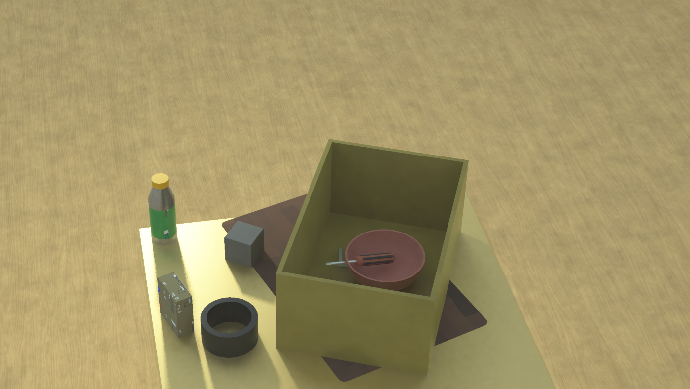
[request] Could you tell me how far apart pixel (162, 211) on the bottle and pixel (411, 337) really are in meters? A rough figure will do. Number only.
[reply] 0.5
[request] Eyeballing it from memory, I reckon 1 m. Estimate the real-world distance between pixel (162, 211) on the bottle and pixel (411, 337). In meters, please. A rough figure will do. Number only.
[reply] 0.5
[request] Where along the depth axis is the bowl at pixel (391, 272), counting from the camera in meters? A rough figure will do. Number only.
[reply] 2.4
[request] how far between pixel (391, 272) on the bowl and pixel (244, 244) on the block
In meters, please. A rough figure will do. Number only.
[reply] 0.3
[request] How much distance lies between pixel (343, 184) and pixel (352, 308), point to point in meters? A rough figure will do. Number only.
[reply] 0.4
